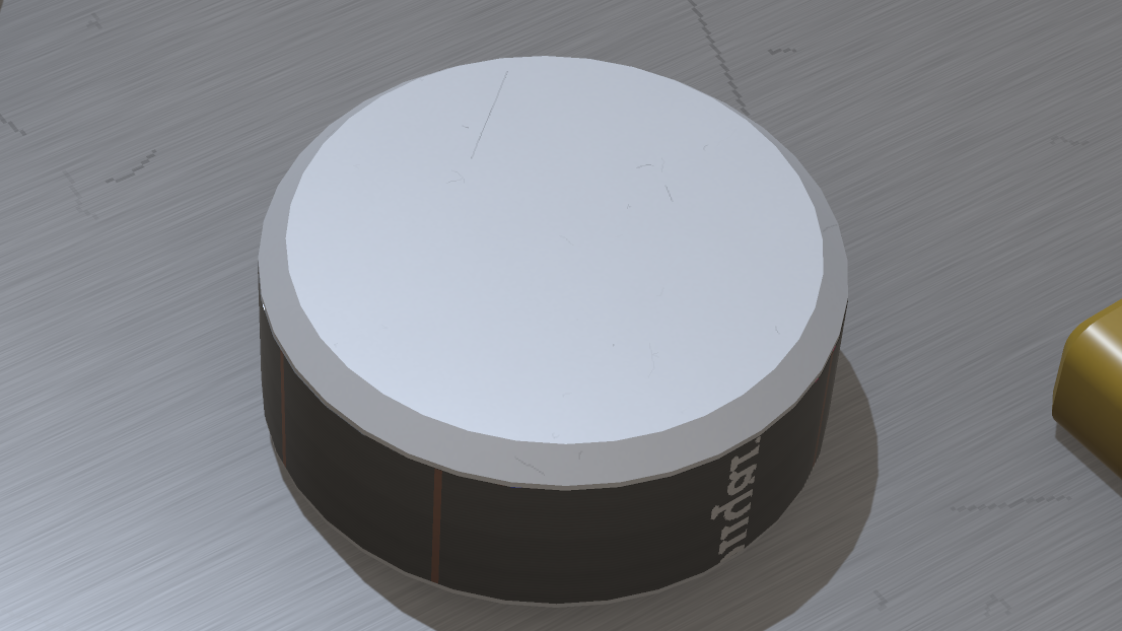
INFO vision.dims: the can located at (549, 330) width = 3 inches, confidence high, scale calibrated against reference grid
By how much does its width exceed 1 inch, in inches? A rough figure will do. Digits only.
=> 2
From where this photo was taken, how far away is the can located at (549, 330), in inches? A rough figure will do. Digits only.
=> 16
